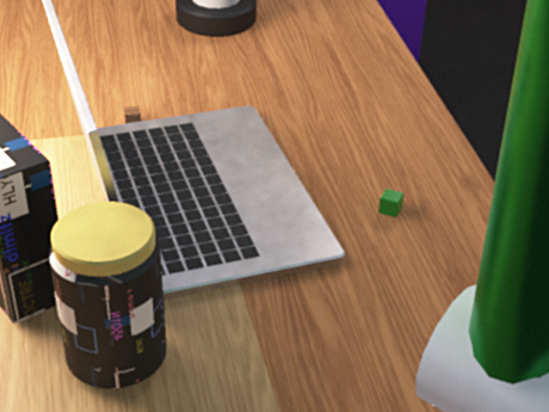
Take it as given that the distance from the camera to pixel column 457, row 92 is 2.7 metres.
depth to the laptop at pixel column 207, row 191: 0.998 metres
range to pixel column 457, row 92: 2.7 metres
